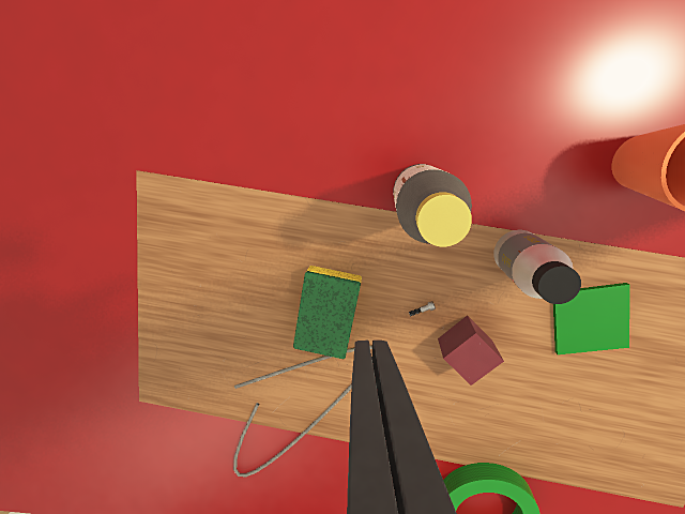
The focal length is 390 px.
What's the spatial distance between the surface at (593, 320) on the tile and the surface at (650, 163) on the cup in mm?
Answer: 164 mm.
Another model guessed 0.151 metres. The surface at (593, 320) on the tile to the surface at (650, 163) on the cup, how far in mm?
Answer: 164 mm.
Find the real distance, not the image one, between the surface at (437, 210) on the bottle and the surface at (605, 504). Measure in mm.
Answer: 461 mm.
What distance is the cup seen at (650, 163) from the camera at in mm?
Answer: 286 mm.
